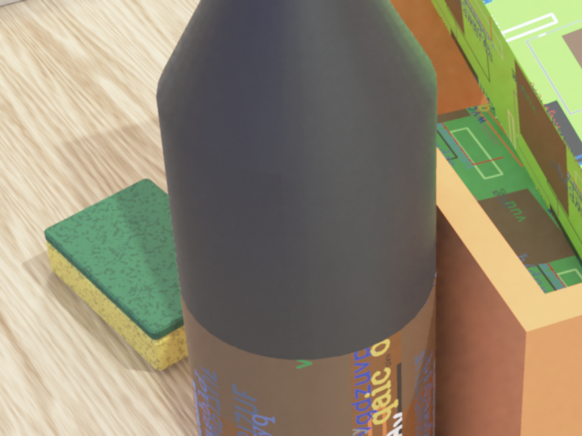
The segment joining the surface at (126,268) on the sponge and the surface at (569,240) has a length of 20.9 centimetres.
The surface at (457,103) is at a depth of 85.6 centimetres.
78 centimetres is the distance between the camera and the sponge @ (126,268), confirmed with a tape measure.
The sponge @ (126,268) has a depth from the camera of 78 centimetres.
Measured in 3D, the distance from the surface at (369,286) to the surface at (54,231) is 30.1 centimetres.
